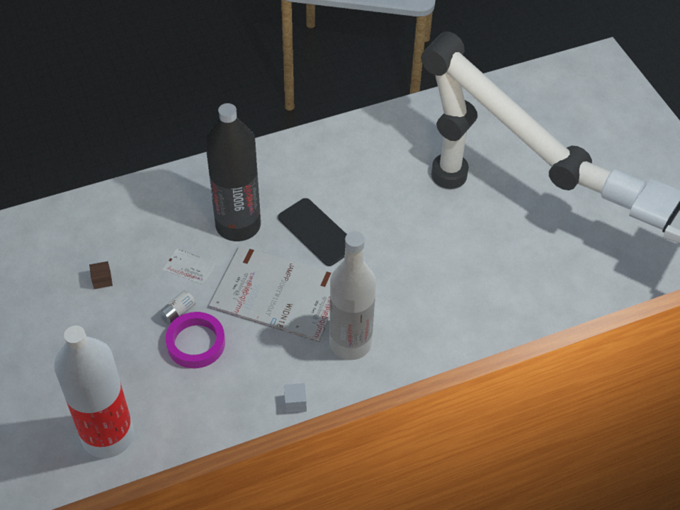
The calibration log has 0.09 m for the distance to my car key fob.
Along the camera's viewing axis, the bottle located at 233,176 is 1.94 m out.
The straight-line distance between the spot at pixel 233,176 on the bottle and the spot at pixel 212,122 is 1.45 m.
